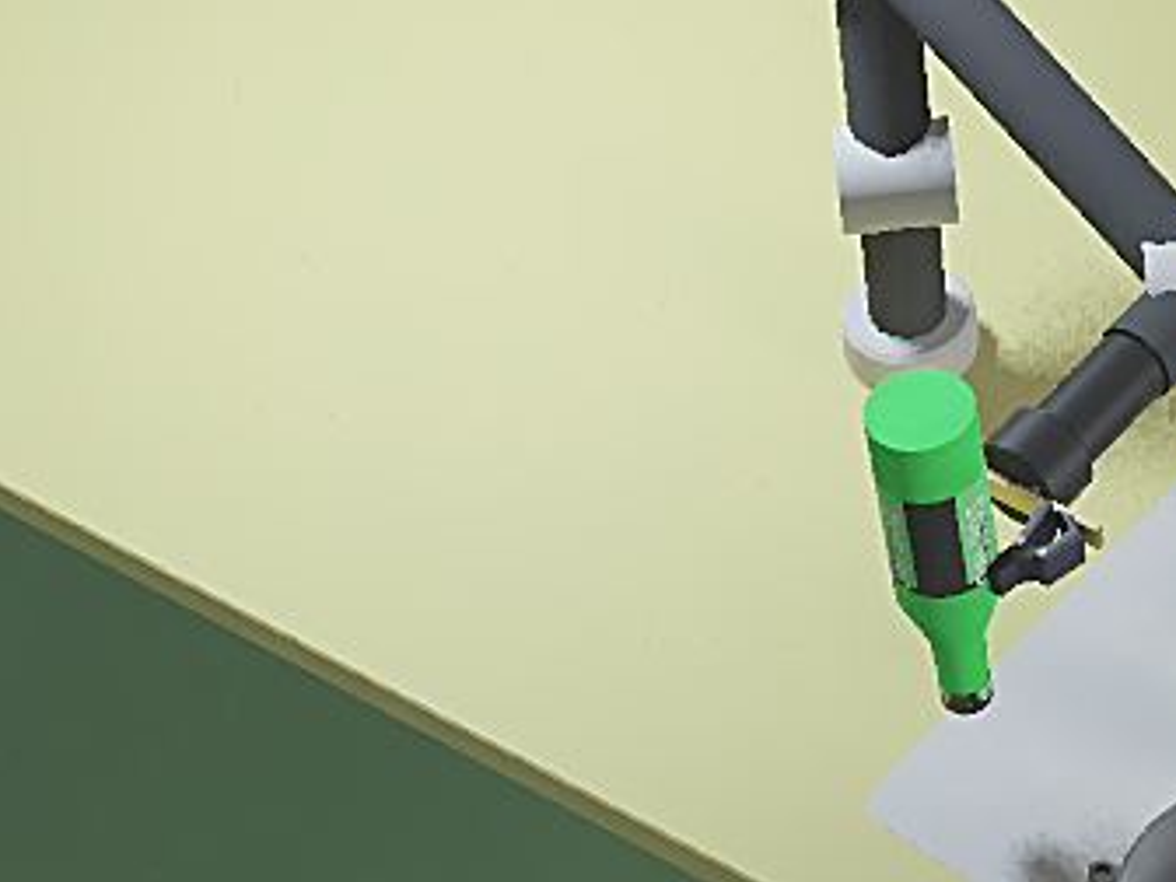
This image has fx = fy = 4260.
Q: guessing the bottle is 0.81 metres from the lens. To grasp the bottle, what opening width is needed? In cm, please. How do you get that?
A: Distance from the camera ≈ 227.9 cm
Edge pixels: (888, 551), (995, 533)
Size in pixels = sqrt((995 - 888)^2 + (551 - 533)^2) = 109 px
Physical size = distance from the camera * size in pixels / focal length = 227.9 * 109 / 4260 = 5.8 cm
